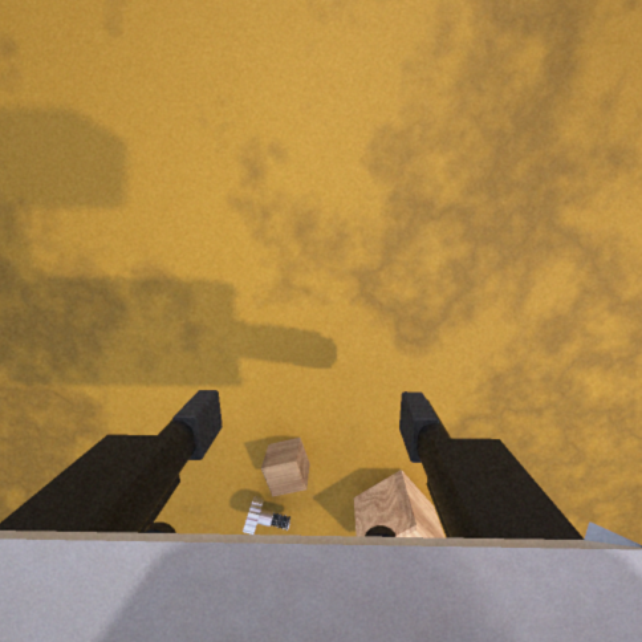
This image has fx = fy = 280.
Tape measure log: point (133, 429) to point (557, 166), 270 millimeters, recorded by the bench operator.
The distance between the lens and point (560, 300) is 141 millimeters.
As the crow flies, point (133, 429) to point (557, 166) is 270 millimeters.
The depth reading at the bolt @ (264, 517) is 178 millimeters.
